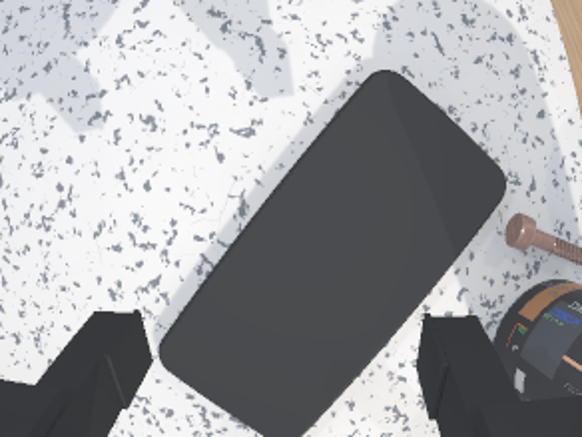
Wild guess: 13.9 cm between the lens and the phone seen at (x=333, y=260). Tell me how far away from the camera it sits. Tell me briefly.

Around 15.9 cm.

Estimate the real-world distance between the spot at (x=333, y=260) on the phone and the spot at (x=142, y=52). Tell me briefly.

Around 11.8 cm.

